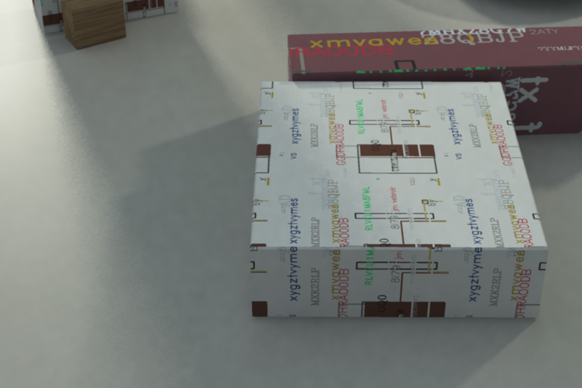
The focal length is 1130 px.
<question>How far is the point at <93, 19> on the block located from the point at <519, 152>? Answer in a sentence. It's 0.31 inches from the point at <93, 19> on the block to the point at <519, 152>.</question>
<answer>About 11.7 inches, going by the photo. Is 0.31 inches a typo?</answer>
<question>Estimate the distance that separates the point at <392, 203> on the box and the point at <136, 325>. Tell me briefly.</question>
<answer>4.9 inches or so.</answer>
